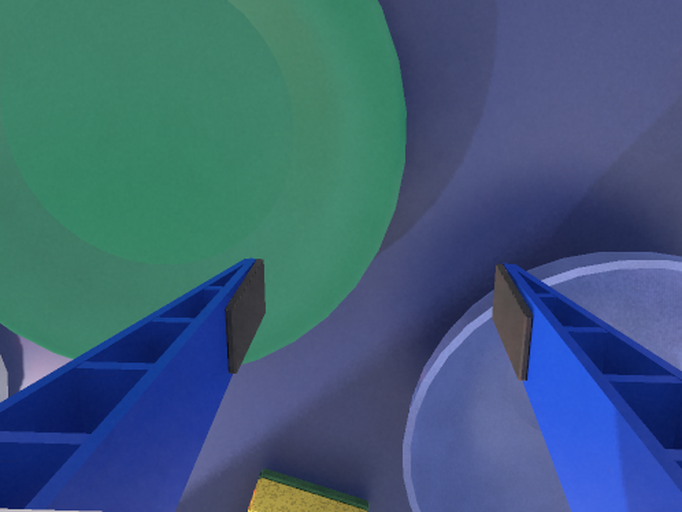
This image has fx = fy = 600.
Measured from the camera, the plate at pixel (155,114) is 9.9 in away.
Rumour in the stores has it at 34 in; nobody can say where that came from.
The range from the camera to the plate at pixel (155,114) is 9.9 in.
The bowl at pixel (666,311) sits 9.9 in from the camera.
